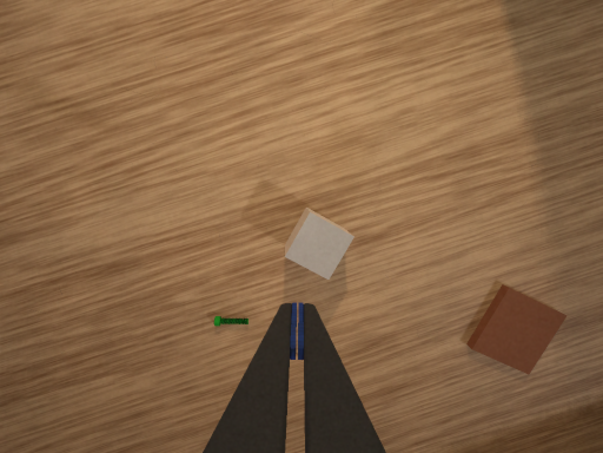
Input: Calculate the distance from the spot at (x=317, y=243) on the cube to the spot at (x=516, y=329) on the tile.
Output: About 24 cm.
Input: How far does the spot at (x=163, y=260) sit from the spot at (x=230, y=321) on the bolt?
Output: About 8.8 cm, straight-line.
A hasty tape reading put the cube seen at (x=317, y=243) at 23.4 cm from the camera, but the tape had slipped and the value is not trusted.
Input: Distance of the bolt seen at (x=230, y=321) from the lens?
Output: 27.6 cm or so.
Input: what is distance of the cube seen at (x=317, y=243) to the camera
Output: Close to 23.1 cm.
